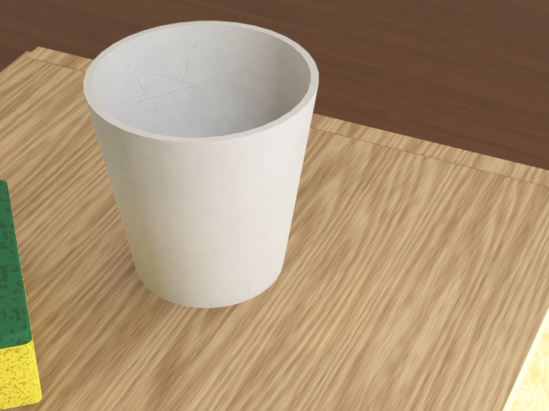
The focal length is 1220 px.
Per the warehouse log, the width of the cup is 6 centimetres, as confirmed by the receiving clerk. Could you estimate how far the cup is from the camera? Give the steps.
Real size = 6.0 cm, as given
Opposite edges: (113, 190), (308, 132)
Size in pixels = sqrt((308 - 113)^2 + (190 - 132)^2) = 203 px
Depth = focal length * real size / size in pixels = 1220 * 6.0 / 203 = 36.1 cm
